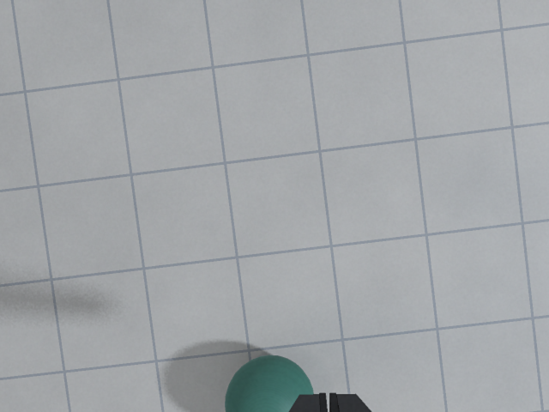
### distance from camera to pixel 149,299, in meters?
0.261m

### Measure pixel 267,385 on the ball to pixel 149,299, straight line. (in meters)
0.081m

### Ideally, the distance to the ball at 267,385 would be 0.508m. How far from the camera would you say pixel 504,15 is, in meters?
0.241m

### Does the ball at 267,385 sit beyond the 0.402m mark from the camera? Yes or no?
no

